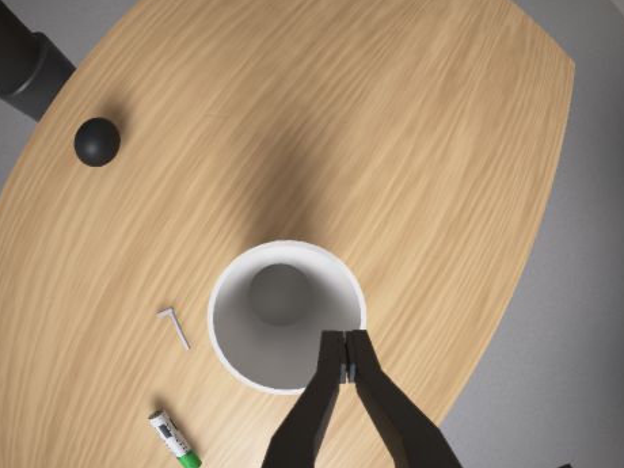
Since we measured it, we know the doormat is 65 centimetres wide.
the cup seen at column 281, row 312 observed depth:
25.7 centimetres
